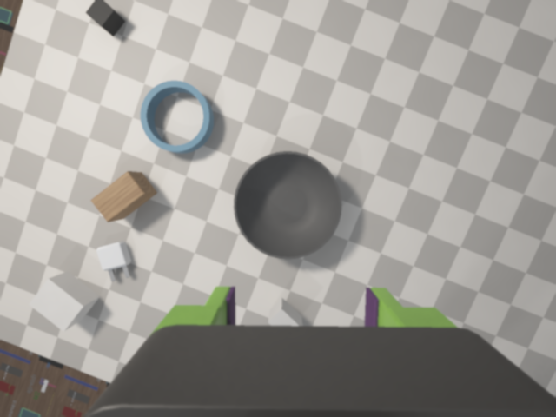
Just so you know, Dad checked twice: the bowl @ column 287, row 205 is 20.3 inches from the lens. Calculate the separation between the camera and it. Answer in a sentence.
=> The range from the camera to the bowl @ column 287, row 205 is 20.3 inches.
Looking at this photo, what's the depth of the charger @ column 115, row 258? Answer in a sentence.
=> The scene depth at the charger @ column 115, row 258 is 20.3 inches.
